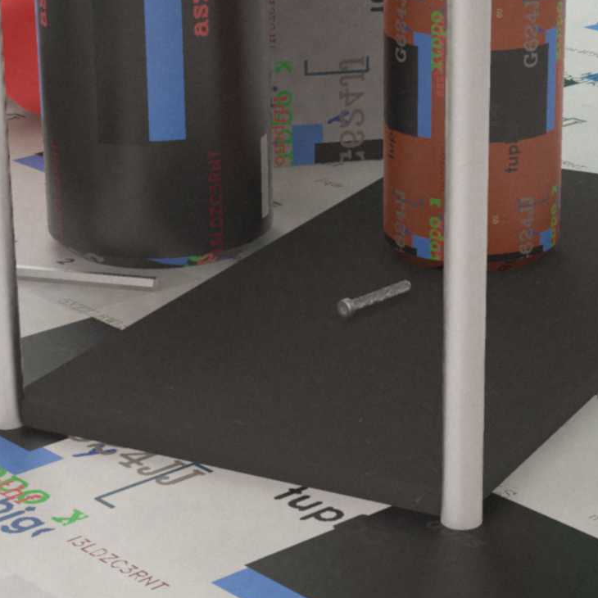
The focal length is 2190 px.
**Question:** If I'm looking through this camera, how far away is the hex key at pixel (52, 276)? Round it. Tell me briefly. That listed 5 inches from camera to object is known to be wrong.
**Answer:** 31 inches from the camera.

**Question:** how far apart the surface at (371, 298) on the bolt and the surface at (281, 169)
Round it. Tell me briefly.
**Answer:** 8 inches

